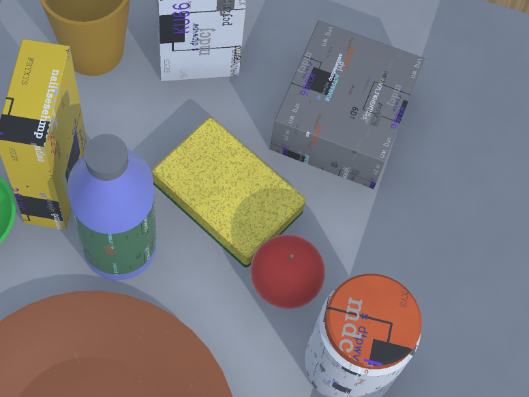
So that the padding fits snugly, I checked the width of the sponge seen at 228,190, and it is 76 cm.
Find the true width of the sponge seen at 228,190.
76 cm can't be right. It looks like about 76 millimetres.
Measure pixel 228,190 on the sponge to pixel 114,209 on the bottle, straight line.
156 millimetres
